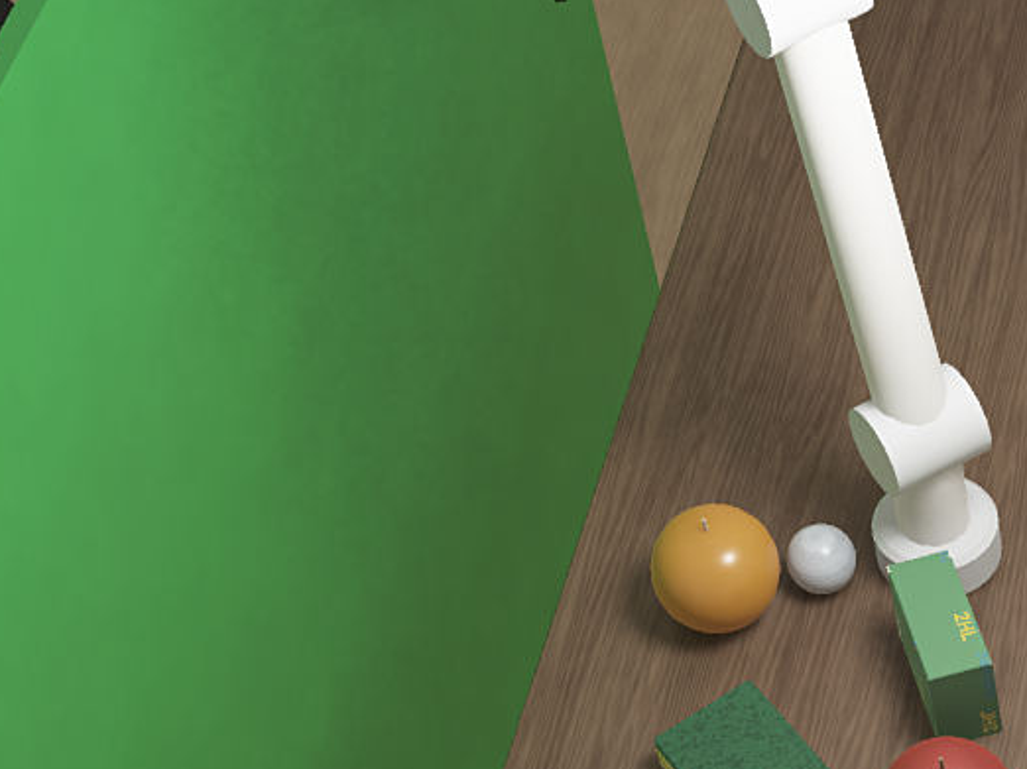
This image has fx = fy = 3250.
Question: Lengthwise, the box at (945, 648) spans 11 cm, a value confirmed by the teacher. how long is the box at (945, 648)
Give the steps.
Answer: Physical size ≈ 11.0 cm (from the question)
No estimate is needed, so the answer is 11.0 cm.
